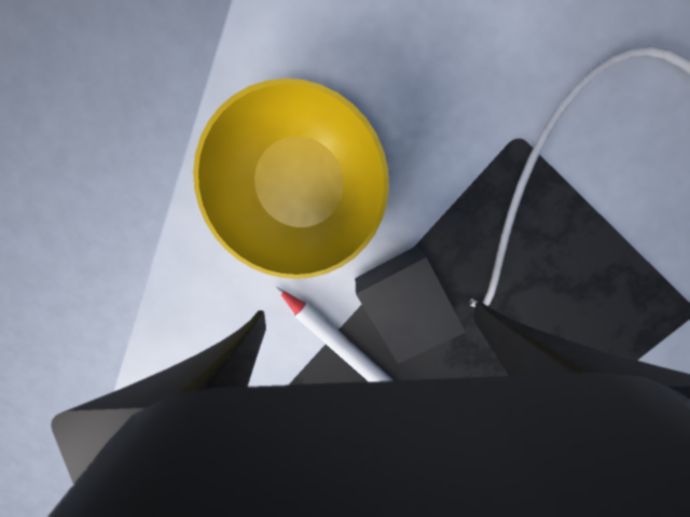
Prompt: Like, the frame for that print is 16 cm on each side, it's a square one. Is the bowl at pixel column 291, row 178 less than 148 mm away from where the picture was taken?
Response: No

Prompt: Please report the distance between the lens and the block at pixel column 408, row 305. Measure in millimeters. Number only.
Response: 218

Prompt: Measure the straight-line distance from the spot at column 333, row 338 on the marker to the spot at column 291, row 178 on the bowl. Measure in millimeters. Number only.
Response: 122

